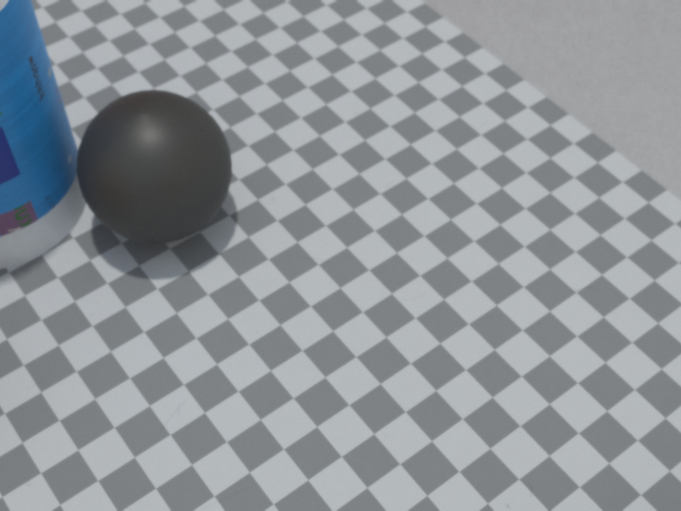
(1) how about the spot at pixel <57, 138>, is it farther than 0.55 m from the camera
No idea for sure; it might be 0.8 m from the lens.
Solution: No.
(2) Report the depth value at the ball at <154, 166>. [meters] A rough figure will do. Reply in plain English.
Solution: About 0.27 m.
